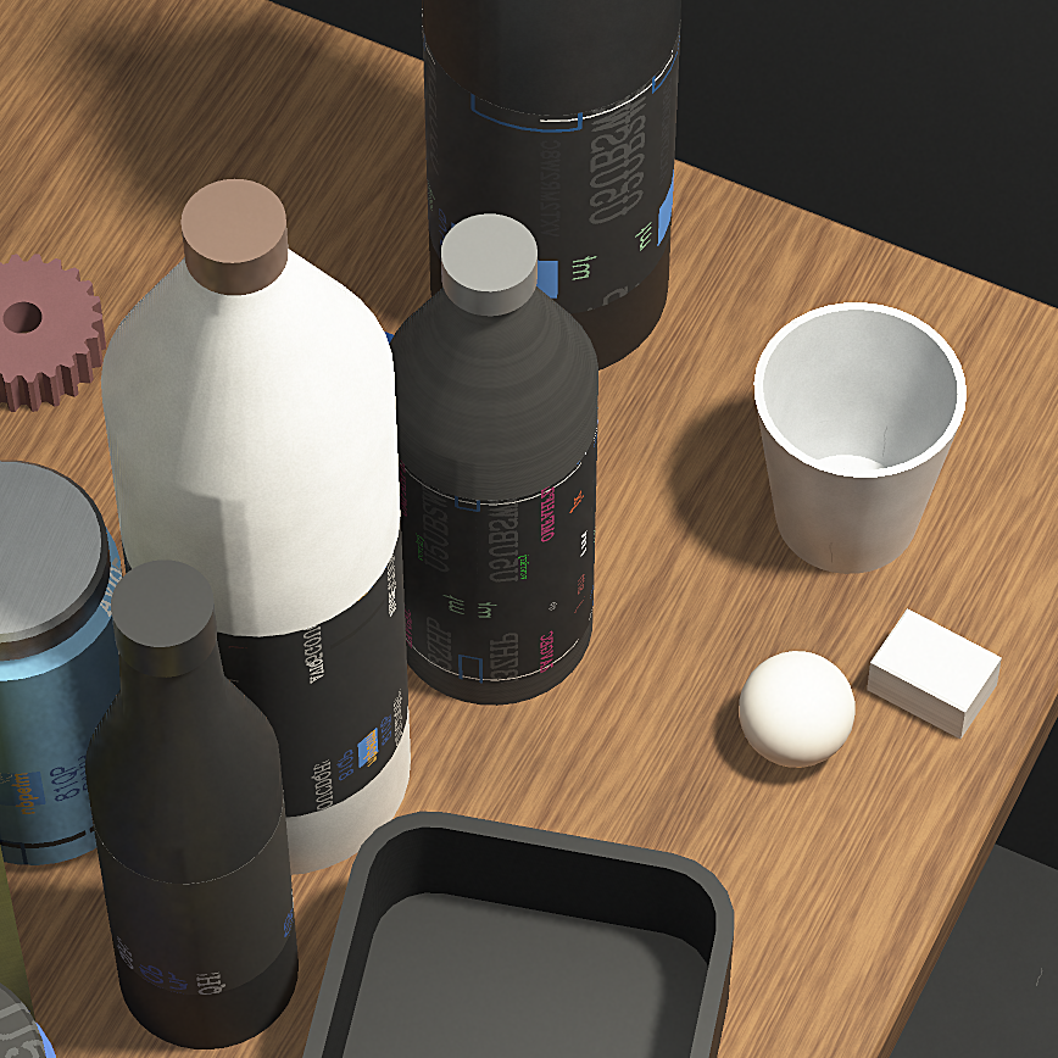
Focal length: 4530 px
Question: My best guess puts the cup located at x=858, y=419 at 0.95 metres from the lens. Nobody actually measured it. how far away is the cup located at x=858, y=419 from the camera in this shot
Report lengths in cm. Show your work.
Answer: Physical size ≈ 6.8 cm
Opposite edges: (755, 396), (939, 471)
Apparent size = √((939 - 755)² + (471 - 396)²) = 199 px
Depth = focal length · physical size / apparent size = 4530 · 6.8 / 199 = 154.8 cm
